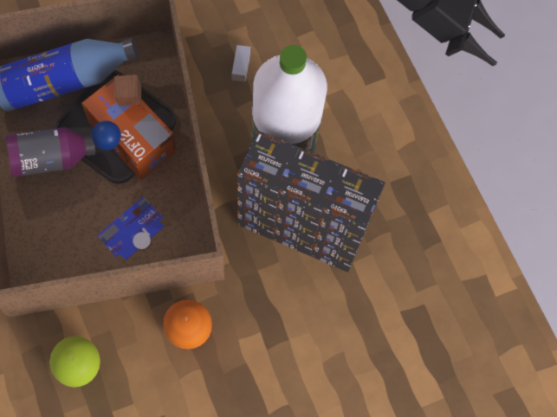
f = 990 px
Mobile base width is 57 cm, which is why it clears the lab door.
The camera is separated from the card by 137.6 cm.
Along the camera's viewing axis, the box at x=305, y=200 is 115.6 cm out.
